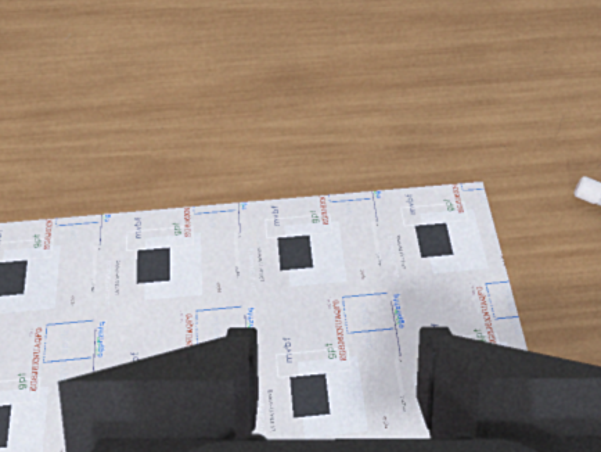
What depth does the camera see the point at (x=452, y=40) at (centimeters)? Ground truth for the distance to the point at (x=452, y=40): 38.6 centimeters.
It's 38.6 centimeters.
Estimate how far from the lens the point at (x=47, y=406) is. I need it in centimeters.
That's 28.8 centimeters.
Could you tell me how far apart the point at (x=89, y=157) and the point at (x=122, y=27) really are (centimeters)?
9.5 centimeters
